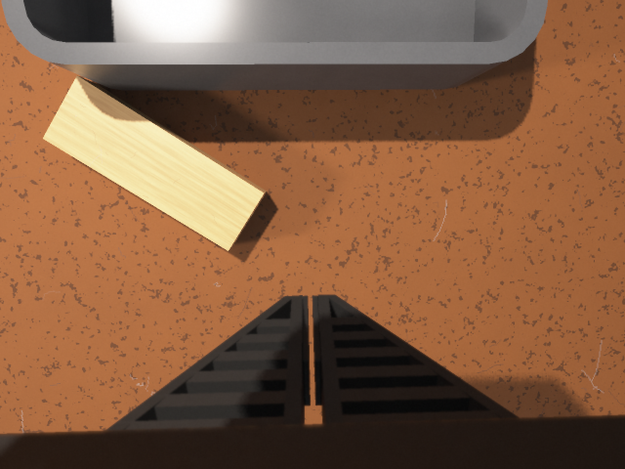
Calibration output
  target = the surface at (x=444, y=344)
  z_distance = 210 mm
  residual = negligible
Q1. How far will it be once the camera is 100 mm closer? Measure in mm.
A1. 110

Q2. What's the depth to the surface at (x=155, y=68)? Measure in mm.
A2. 148

